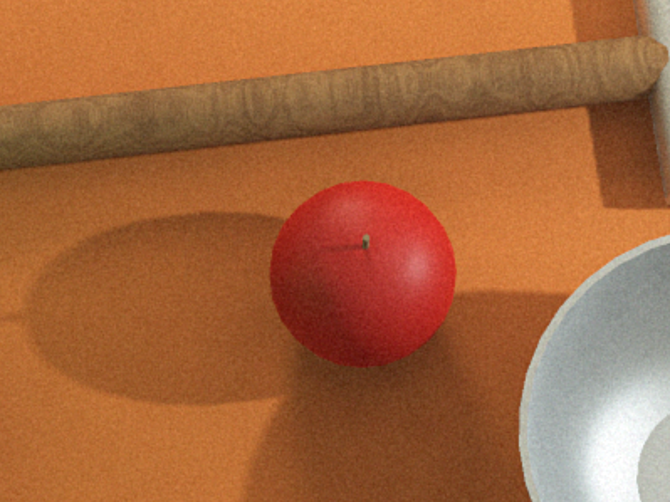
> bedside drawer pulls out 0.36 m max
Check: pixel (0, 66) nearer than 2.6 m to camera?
Yep
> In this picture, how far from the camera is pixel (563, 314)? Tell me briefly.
About 1.6 m from the camera.
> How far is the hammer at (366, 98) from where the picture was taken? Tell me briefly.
1.6 m.
